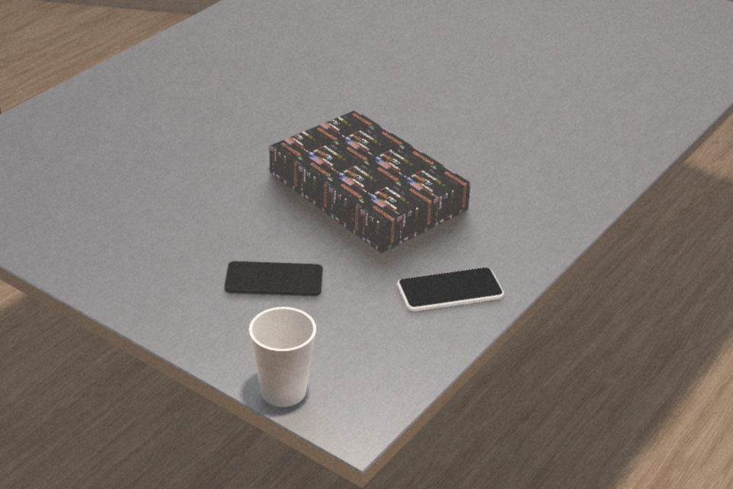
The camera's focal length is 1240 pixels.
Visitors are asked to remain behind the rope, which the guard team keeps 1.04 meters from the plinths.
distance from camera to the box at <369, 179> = 1.99 meters
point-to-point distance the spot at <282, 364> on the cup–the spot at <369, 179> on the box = 0.49 meters
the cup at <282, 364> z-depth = 1.59 meters
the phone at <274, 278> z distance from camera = 1.86 meters
